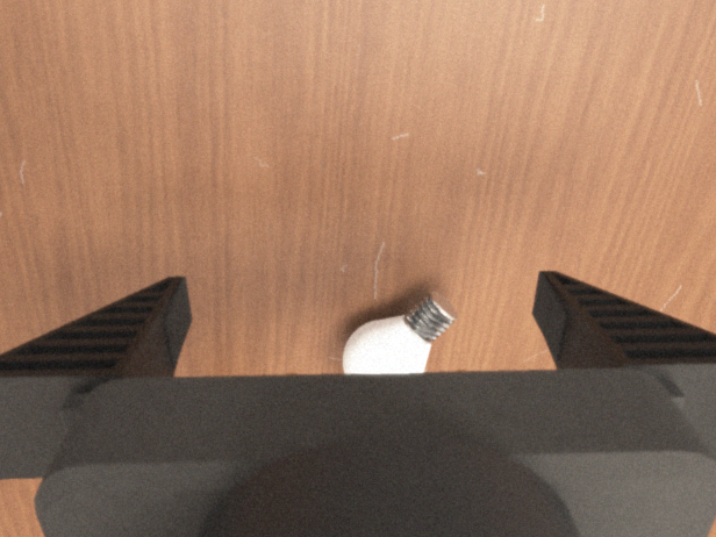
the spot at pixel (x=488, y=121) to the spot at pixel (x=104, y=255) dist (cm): 17
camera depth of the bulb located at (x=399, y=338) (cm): 25
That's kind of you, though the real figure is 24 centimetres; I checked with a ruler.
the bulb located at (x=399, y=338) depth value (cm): 24
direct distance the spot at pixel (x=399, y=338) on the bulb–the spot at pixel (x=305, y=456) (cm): 16
